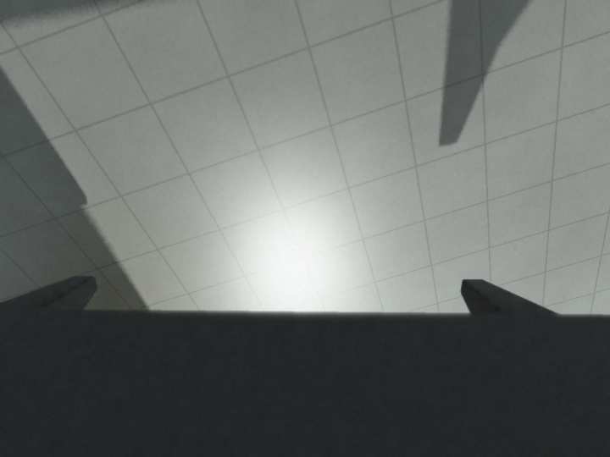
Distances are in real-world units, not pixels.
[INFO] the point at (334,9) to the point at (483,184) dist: 7.5 centimeters.
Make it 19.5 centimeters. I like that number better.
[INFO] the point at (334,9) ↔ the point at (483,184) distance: 7.5 centimeters.
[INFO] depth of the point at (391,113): 12 centimeters.
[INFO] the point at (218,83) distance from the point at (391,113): 5 centimeters.
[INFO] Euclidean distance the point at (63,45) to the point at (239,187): 5.8 centimeters.
